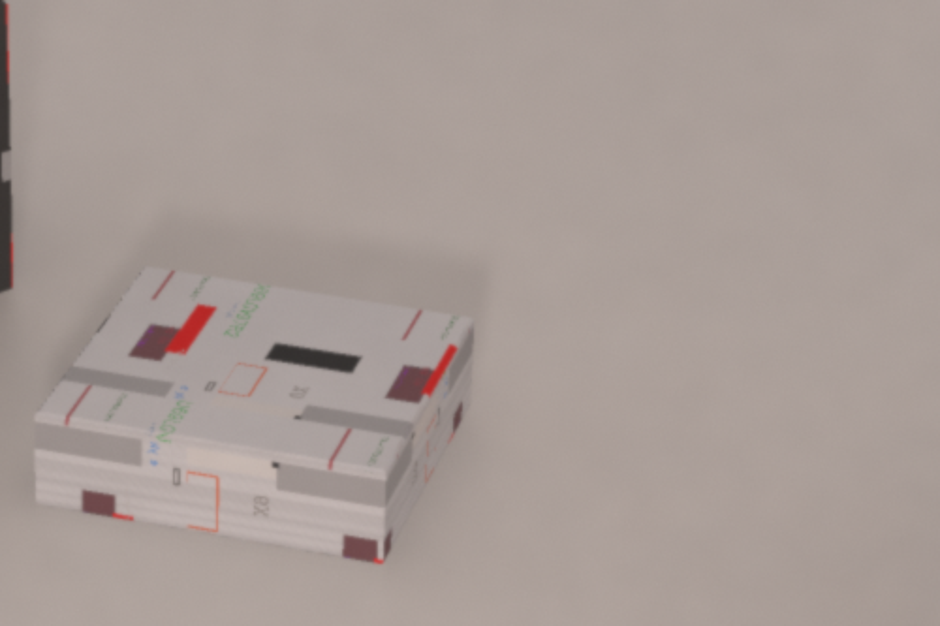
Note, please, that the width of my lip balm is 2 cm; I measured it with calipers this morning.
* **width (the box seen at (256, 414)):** 9 cm
